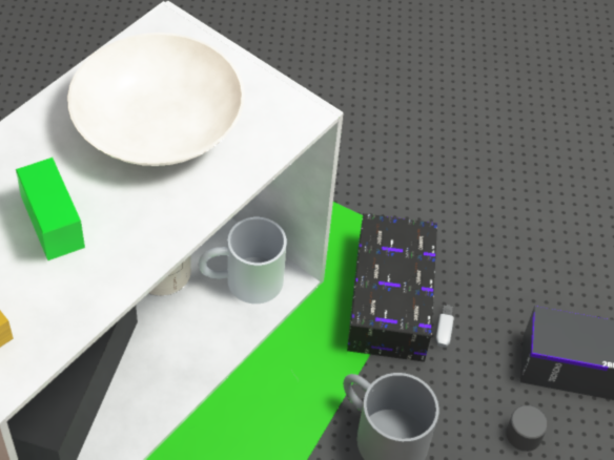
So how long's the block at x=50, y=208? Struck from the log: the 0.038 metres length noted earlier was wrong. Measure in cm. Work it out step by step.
Depth ≈ 113.6 cm
Edge pixels: (32, 164), (69, 252)
Size in pixels = √((69 - 32)² + (252 - 164)²) = 95 px
Focal length ≈ 1180 px
True size = depth · size in pixels / focal length = 113.6 · 95 / 1180 = 9.1 cm
